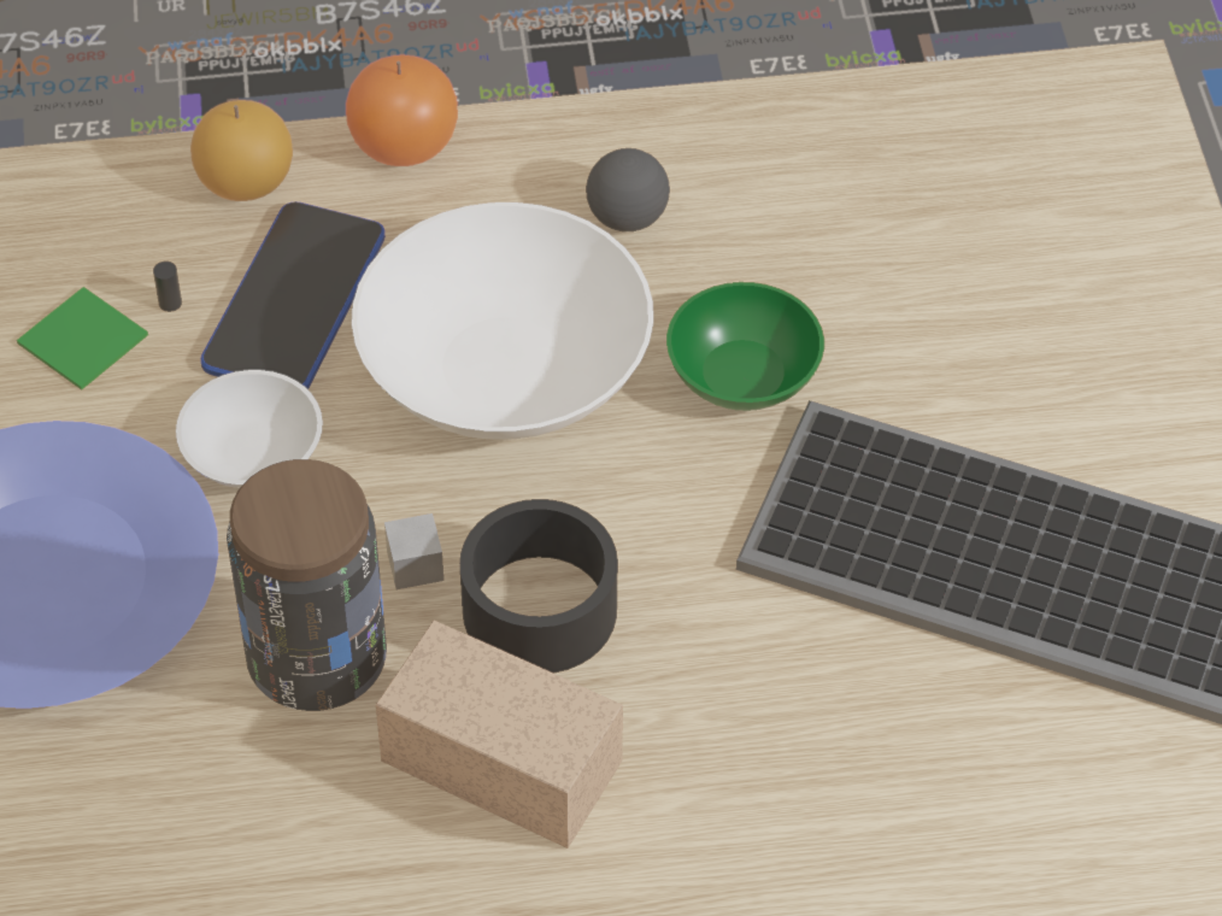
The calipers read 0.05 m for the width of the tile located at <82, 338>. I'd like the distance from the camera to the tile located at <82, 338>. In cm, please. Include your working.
Actual size = 5.0 cm, as given
Edges: (47, 366), (116, 309)
Size in the image = √((116 - 47)² + (366 - 309)²) = 89 px
Focal length ≈ 2960 px
Depth = focal length · actual size / size in the image = 2960 · 5.0 / 89 = 166.3 cm
